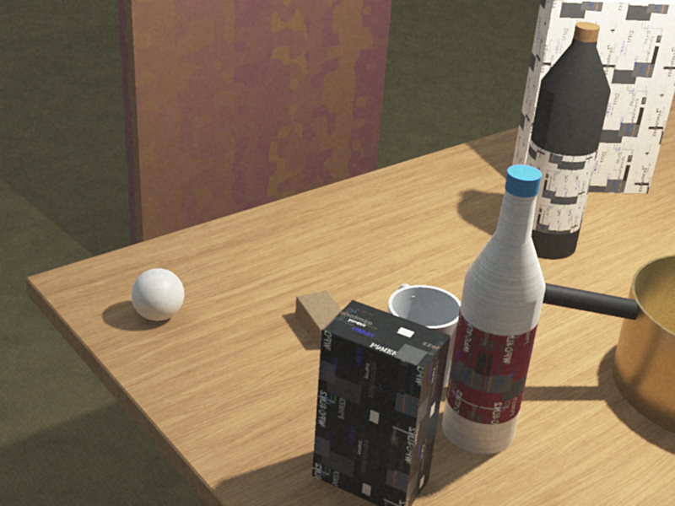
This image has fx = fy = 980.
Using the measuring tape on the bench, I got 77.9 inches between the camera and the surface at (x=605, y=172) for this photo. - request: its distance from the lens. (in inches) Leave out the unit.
77.9
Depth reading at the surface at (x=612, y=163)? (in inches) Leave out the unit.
77.5
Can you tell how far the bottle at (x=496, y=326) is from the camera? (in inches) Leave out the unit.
47.9
